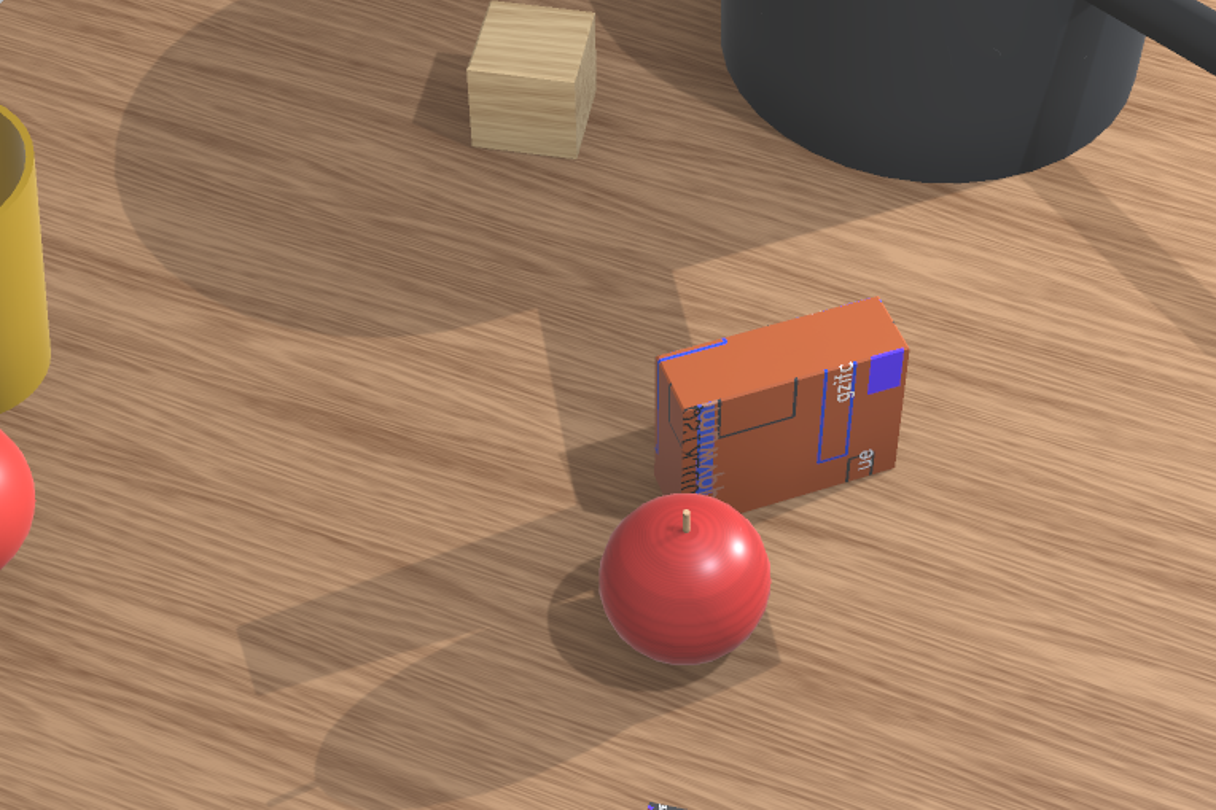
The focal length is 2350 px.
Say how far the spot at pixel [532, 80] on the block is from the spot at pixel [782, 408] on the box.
Roughly 217 mm in a straight line.
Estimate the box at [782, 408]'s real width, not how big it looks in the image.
Just about 97 mm.
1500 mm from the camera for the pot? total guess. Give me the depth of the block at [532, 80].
Maybe 995 mm.
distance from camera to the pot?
The pot sits about 963 mm away.
